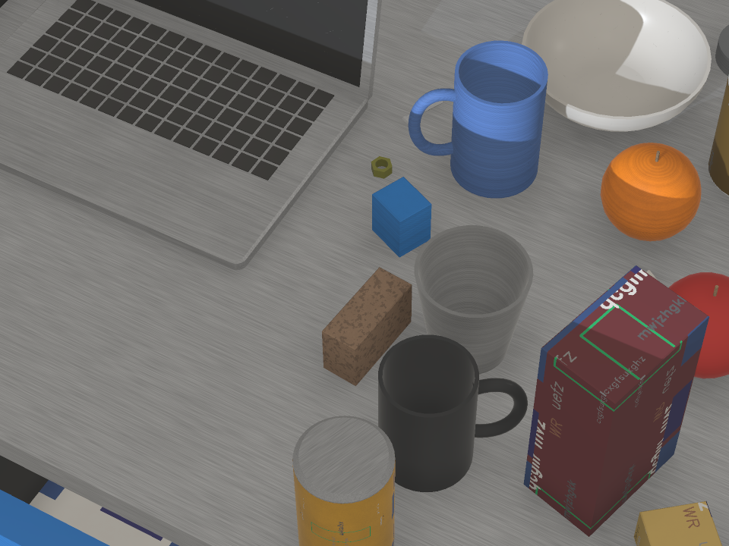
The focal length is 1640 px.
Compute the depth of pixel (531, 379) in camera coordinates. Approximately 123.9 cm.
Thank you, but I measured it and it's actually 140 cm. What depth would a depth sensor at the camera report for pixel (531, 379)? 140 cm.
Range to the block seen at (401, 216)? Approximately 144.7 cm.
